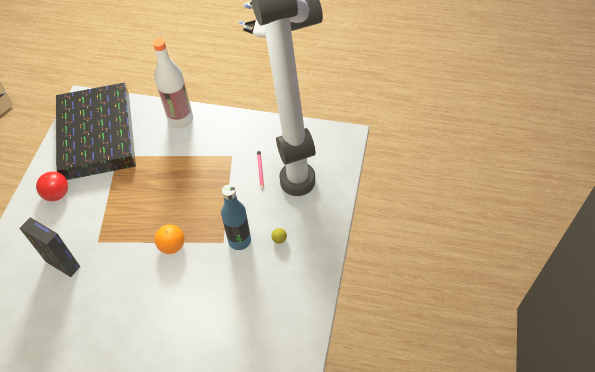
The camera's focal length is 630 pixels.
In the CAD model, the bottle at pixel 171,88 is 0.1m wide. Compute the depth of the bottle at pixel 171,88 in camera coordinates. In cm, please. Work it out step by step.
Physical size = 10.0 cm (from the question)
Opposite edges: (157, 86), (183, 79)
Size in the image = √((183 - 157)² + (86 - 79)²) = 27 px
Depth = focal length · physical size / size in the image = 630 · 10.0 / 27 = 233.3 cm
